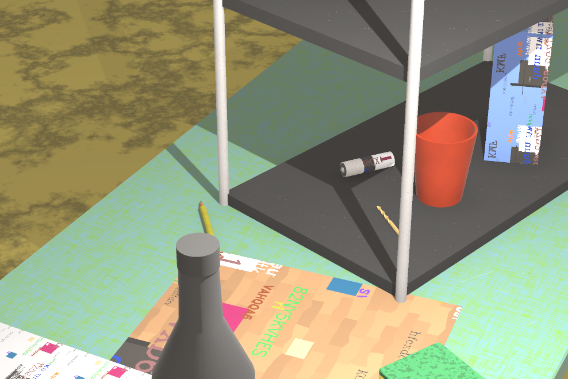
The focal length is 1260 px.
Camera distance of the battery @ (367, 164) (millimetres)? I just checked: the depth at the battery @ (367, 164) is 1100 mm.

1100 mm

